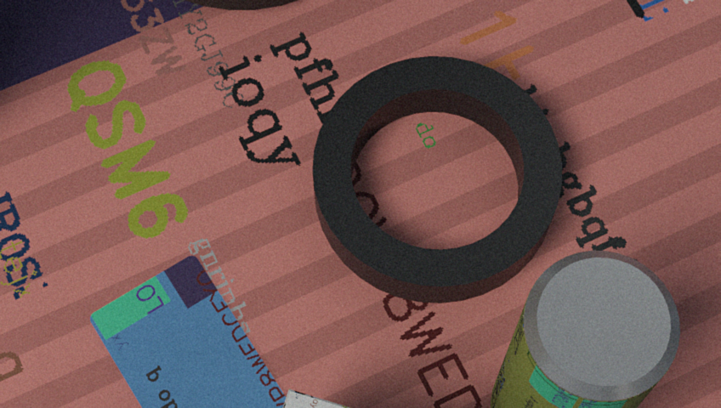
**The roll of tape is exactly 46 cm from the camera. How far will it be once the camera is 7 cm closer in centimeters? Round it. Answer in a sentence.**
It works out to 39 cm.

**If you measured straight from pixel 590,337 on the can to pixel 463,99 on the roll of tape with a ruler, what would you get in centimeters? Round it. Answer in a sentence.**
It comes to 14 cm.

